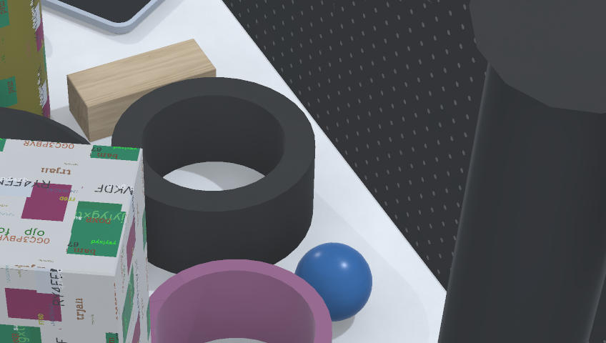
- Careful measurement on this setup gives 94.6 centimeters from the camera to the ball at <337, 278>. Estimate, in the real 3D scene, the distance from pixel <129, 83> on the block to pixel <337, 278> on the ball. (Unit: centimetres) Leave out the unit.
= 19.6
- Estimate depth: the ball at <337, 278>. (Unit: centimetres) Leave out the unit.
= 94.6
